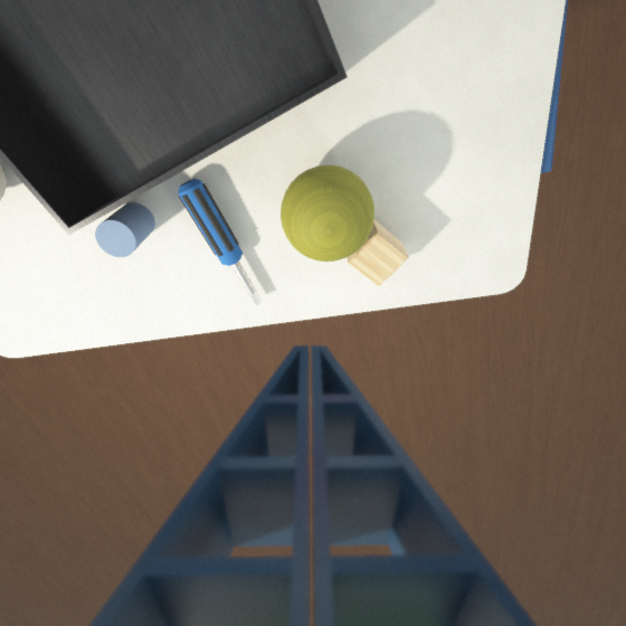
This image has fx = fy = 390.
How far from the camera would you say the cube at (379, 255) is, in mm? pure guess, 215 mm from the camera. 254 mm
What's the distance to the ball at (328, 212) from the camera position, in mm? 211 mm
